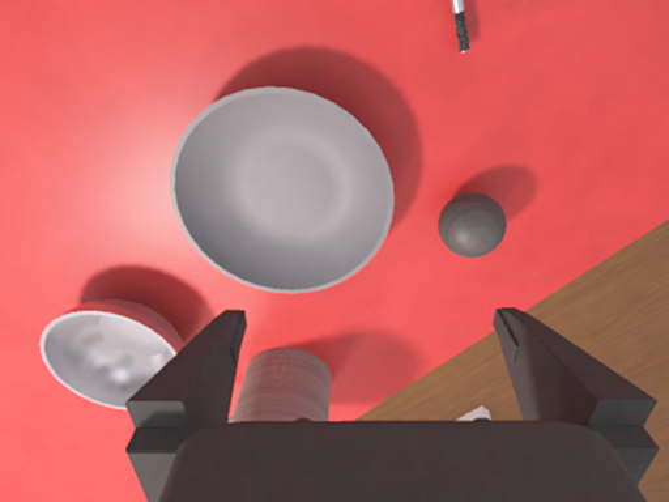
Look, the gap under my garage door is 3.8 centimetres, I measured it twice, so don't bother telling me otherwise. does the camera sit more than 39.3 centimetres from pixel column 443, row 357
no

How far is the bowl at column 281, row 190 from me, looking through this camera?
approximately 25.9 centimetres

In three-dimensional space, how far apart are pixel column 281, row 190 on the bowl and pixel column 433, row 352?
approximately 18.2 centimetres

